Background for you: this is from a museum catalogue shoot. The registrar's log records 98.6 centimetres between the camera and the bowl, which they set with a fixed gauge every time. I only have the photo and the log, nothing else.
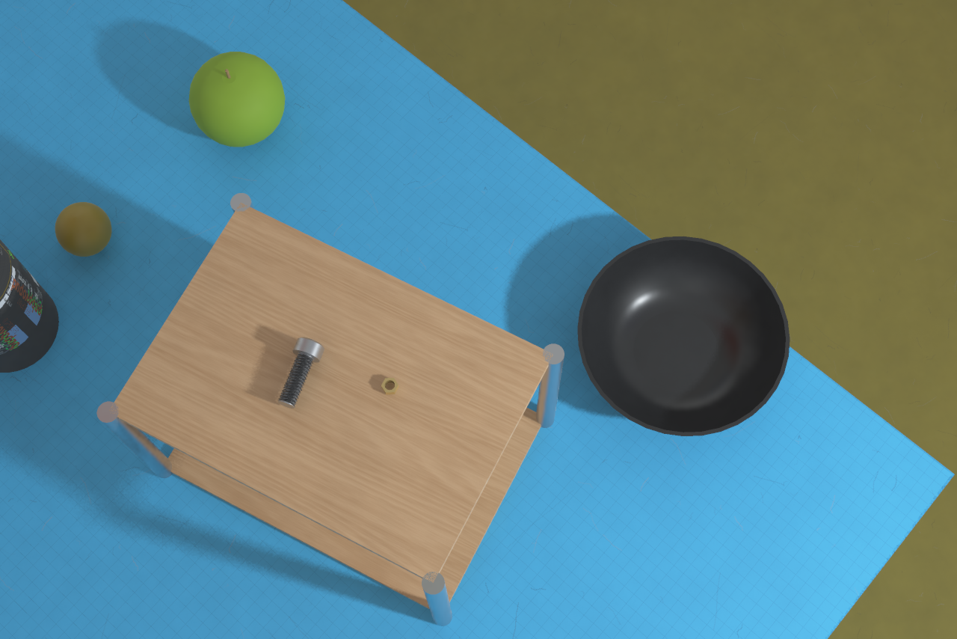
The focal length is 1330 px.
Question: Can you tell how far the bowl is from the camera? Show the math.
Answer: Depth = 98.6 cm (your figure)
So the depth is 98.6 cm.
